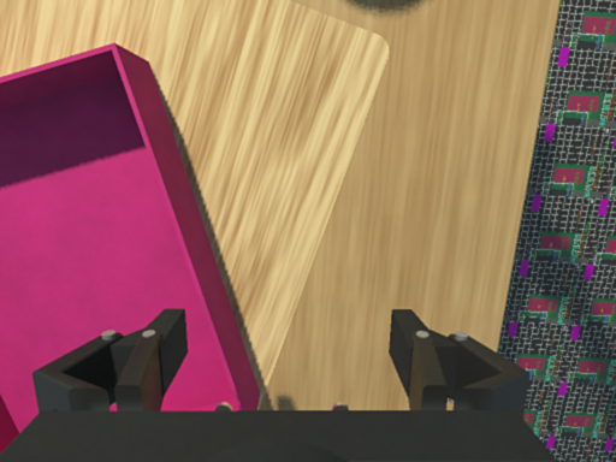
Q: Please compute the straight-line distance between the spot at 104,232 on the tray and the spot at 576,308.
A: approx 55.9 inches
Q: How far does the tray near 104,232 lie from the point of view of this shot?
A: Estimated at 10.2 inches.
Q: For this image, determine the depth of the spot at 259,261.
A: Around 10.5 inches.
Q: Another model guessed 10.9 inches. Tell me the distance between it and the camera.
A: Looks like 10.5 inches.
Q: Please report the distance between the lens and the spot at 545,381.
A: 51.1 inches from the camera.
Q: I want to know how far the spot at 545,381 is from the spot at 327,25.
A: I'd say 57.3 inches.
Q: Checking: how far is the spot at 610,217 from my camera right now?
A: That's 46.5 inches.
